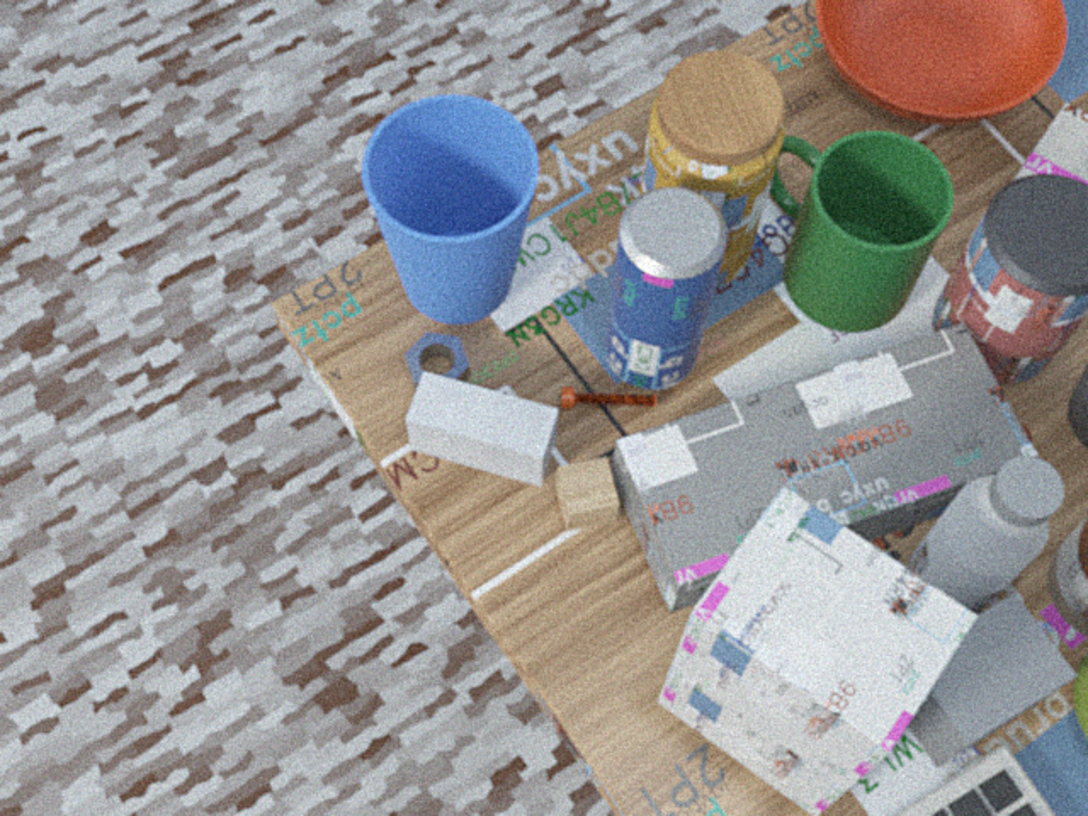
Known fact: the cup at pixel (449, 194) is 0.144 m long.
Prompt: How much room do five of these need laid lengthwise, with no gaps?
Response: 0.72 m

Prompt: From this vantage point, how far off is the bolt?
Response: 0.919 m

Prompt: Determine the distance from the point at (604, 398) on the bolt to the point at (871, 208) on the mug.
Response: 0.224 m

